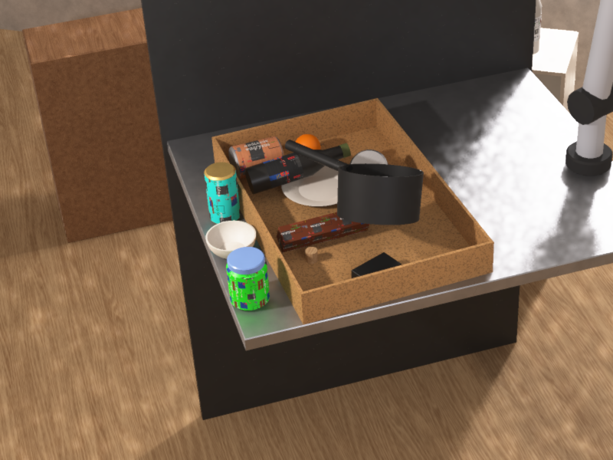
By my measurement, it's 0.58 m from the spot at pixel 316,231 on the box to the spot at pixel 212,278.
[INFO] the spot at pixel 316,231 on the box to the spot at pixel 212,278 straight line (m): 0.58
